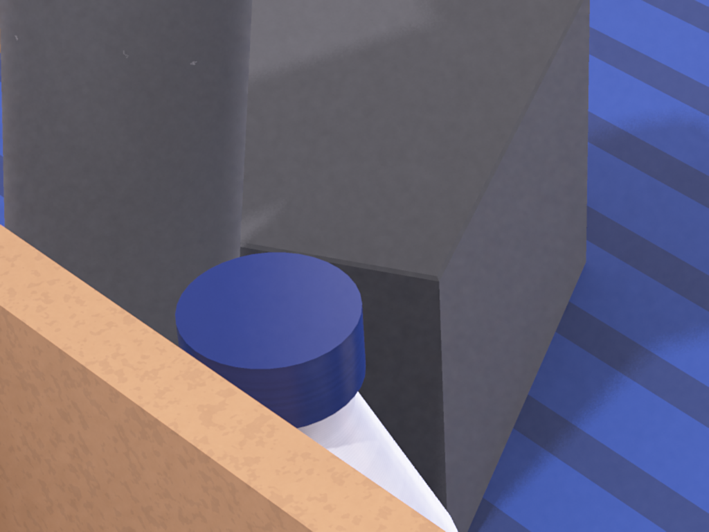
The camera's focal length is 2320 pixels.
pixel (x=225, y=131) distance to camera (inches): 16.7
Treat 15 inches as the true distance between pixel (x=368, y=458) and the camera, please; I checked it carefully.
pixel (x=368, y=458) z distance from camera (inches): 15
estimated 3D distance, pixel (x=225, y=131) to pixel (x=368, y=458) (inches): 2.9
